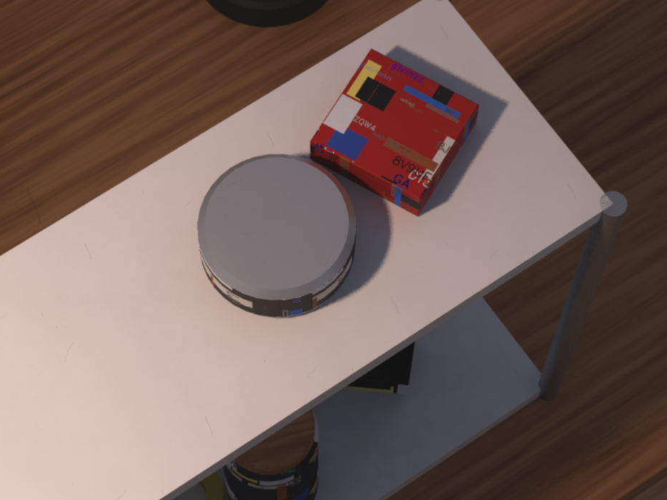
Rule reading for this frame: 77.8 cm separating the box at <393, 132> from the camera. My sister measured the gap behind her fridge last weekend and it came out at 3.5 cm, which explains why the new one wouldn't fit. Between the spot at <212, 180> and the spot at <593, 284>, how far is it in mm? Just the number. 178
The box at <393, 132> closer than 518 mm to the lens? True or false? false
